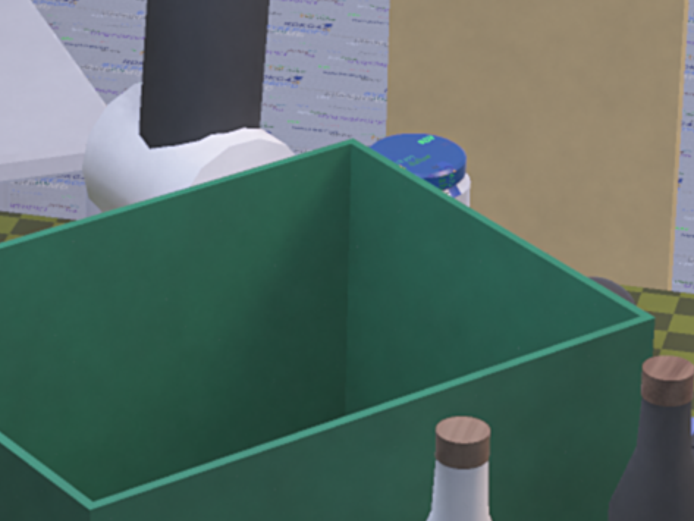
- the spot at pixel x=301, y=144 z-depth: 522 cm
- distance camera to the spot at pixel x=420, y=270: 275 cm
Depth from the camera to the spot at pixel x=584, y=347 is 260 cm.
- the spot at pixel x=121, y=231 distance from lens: 275 cm
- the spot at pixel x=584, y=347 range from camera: 260 cm
